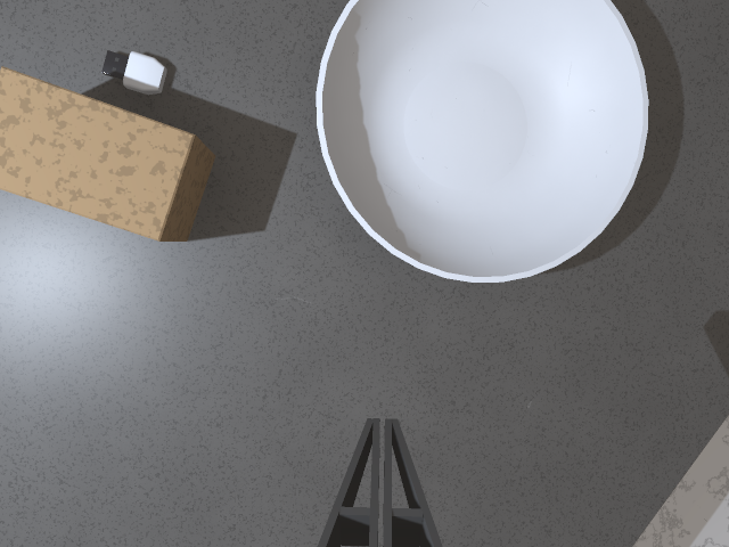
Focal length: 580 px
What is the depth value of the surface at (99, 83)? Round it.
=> 12 in
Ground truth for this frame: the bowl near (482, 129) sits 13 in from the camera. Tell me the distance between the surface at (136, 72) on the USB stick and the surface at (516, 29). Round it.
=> 8 in
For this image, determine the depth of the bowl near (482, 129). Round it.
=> 13 in
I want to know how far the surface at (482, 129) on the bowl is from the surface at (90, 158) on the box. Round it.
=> 8 in
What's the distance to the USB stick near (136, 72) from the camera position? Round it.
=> 12 in
